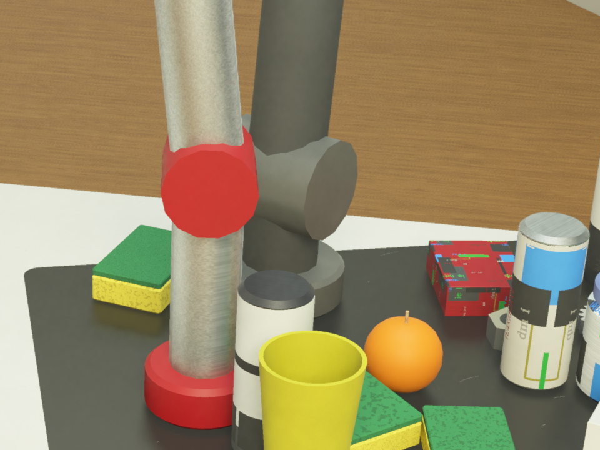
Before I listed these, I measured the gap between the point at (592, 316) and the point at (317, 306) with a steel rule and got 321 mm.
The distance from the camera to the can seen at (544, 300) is 1528 mm.
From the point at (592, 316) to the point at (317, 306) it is 321 mm.
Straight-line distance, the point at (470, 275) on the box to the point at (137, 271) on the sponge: 391 mm.
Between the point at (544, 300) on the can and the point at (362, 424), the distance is 241 mm.
